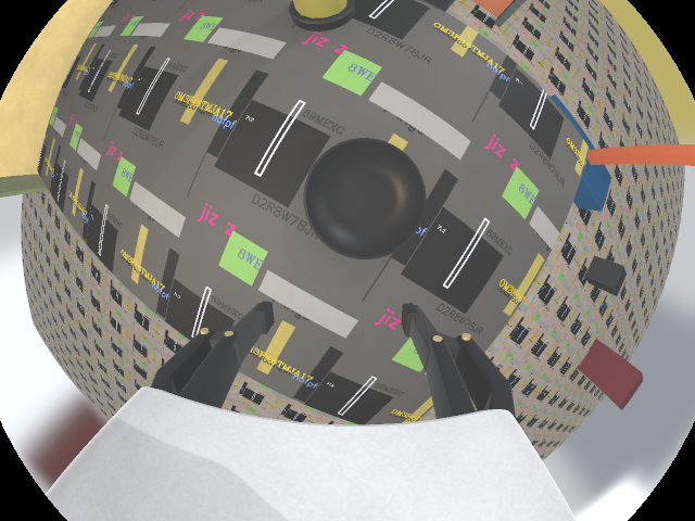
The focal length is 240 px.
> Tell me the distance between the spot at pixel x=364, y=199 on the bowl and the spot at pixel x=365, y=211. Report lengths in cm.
Approx. 1.4 cm.
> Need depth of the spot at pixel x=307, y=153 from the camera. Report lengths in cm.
Approx. 25.7 cm.
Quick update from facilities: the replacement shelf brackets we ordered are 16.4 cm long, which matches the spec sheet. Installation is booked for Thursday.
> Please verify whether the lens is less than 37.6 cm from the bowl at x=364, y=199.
Yes.
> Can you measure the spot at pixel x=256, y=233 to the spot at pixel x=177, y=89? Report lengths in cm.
Approx. 27 cm.
